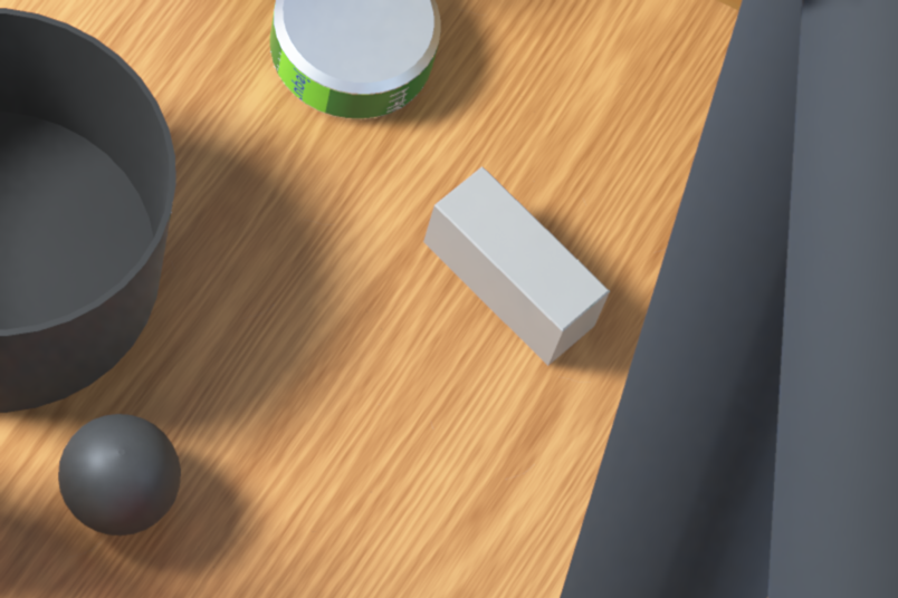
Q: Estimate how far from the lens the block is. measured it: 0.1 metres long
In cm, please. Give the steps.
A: Physical size ≈ 10.0 cm, as given
Endpoints: (445, 195), (584, 334)
Size in pixels = sqrt((584 - 445)^2 + (334 - 195)^2) = 197 px
Focal length ≈ 2790 px
Distance from the camera = focal length * physical size / size in pixels = 2790 * 10.0 / 197 = 141.6 cm
